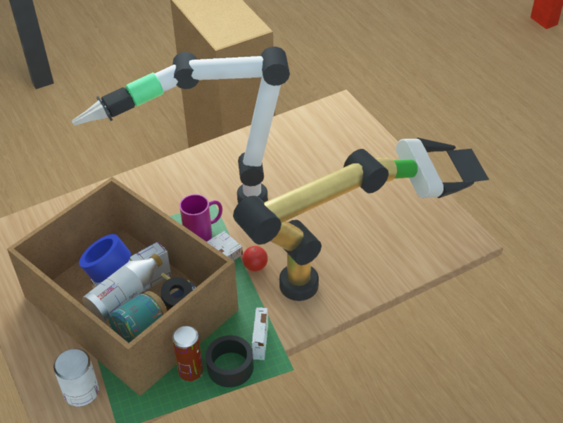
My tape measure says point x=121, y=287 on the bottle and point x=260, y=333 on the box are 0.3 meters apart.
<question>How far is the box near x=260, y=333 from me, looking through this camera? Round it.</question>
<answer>About 1.8 meters.</answer>
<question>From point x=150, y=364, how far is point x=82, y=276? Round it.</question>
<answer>About 0.4 meters.</answer>
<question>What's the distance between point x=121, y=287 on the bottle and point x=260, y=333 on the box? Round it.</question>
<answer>0.3 meters.</answer>
